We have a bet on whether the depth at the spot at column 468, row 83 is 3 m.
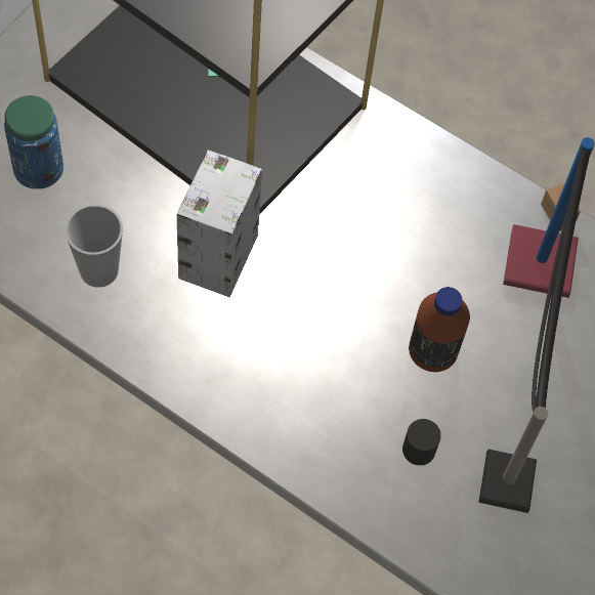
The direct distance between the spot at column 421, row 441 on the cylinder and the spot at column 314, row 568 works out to 0.7 m.
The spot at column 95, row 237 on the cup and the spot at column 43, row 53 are 0.3 m apart.
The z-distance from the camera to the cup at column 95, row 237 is 1.9 m.
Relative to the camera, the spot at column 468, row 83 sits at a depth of 2.9 m.
